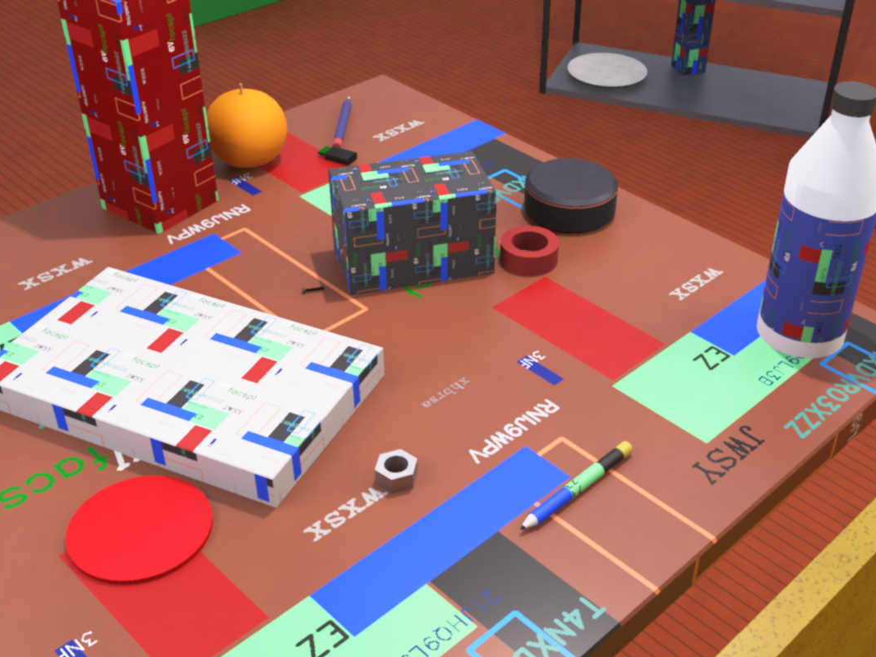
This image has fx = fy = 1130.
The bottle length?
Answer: About 215 millimetres.
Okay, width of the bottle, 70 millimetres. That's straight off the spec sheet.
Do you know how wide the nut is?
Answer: About 29 millimetres.
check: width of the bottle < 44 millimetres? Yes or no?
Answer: No.
